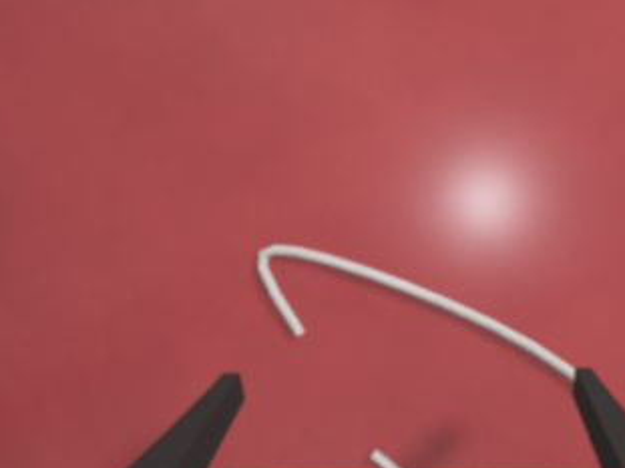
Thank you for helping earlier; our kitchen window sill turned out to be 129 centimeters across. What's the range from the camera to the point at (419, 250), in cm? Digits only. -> 16.5
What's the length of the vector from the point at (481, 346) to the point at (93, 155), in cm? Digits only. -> 17.1
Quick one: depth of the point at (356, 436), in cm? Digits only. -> 18.7
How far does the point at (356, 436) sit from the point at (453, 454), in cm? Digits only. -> 4
